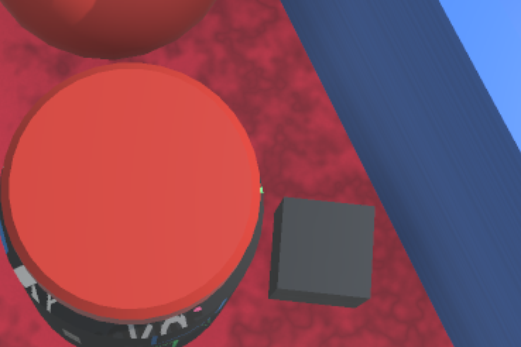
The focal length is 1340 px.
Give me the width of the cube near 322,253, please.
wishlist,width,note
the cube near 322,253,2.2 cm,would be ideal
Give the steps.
Depth ~ 35.9 cm
Edges: (272, 247), (372, 257)
Apparent size = sqrt((372 - 272)**2 + (257 - 247)**2) = 100 px
Physical size = depth * apparent size / focal length = 35.9 * 100 / 1340 = 2.7 cm
